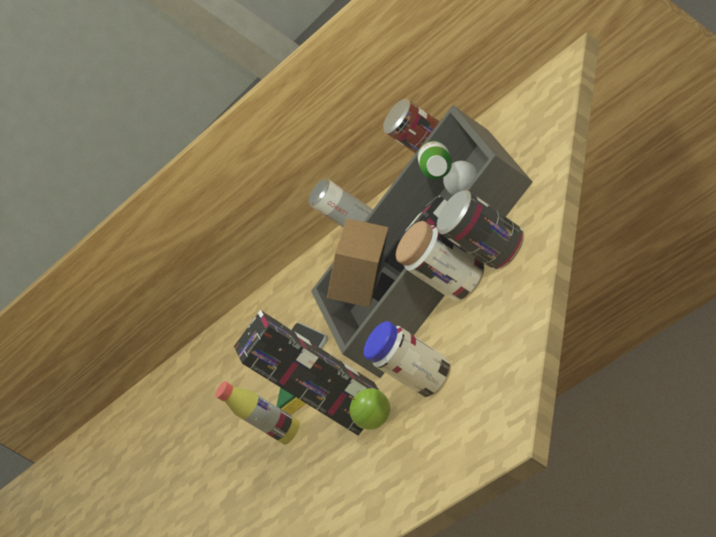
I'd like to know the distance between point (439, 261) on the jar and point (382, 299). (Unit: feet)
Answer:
~0.5 feet
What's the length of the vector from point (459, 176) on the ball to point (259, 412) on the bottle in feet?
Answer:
~1.6 feet
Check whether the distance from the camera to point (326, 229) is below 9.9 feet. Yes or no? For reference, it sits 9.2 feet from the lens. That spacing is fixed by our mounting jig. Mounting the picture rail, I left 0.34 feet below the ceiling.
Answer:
Yes
